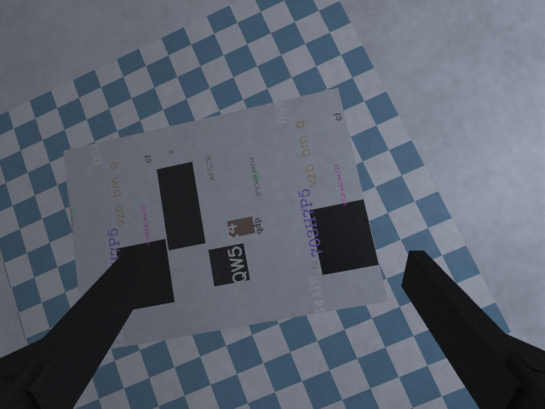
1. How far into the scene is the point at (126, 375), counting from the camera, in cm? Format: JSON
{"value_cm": 27.1}
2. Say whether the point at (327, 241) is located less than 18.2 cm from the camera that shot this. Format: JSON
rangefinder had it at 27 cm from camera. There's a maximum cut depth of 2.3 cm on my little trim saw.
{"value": false}
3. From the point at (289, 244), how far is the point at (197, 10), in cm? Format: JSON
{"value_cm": 27.4}
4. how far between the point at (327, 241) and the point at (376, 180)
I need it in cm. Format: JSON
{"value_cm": 7.6}
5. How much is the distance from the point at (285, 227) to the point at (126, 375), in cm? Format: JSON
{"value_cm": 21.3}
